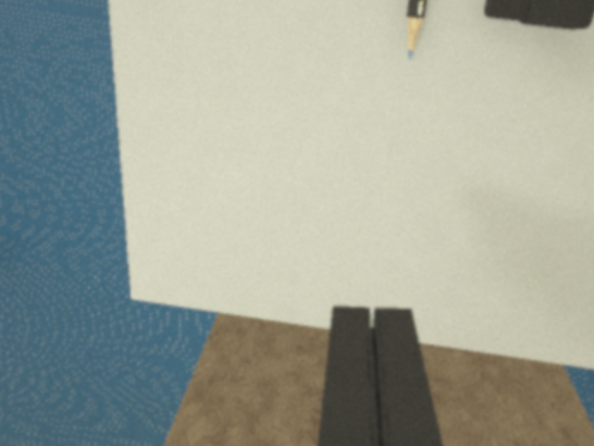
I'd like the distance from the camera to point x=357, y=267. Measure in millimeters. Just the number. 276
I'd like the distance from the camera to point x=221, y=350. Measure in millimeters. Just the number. 637
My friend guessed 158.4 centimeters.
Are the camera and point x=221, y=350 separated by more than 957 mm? No
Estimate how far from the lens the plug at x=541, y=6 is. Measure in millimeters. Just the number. 160
